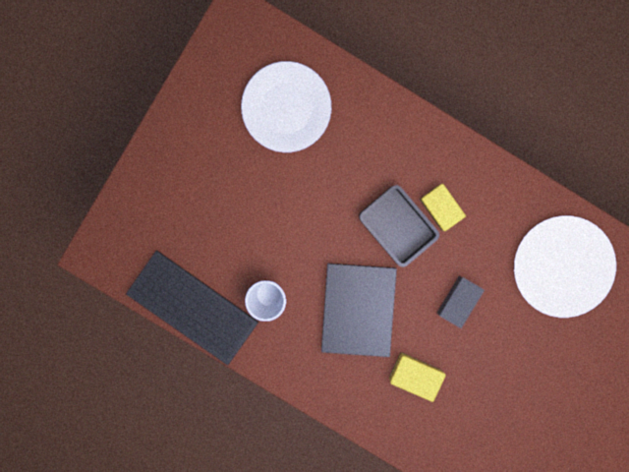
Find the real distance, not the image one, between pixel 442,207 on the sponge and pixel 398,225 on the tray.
0.4 feet
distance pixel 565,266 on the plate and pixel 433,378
1.4 feet
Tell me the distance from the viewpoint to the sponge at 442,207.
4.5 feet or so.
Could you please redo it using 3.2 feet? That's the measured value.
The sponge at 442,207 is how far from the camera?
Using the given value, 3.2 feet.
